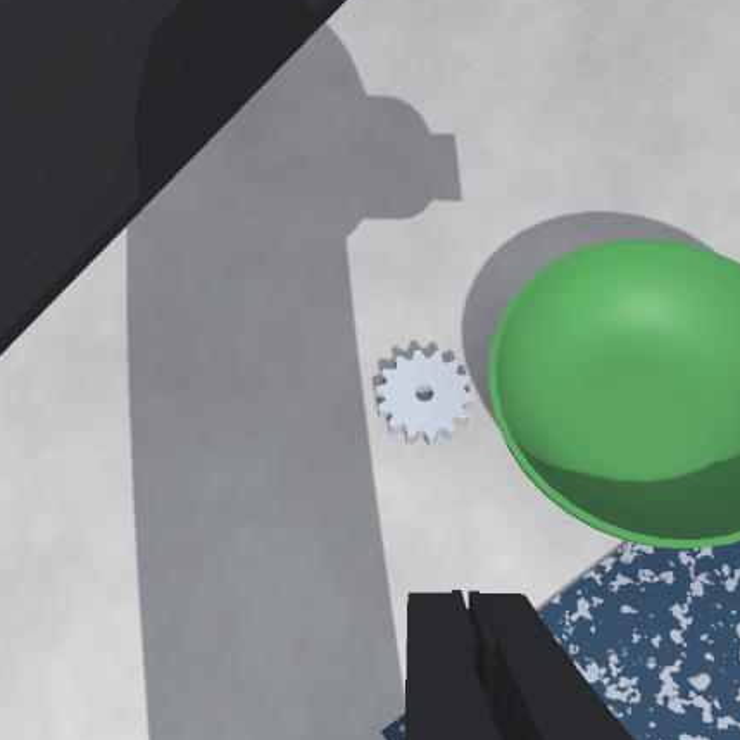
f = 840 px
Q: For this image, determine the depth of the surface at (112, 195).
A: The camera is 496 millimetres from the surface at (112, 195).
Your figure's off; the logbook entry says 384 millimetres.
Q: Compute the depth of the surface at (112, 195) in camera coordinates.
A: That's 384 millimetres.
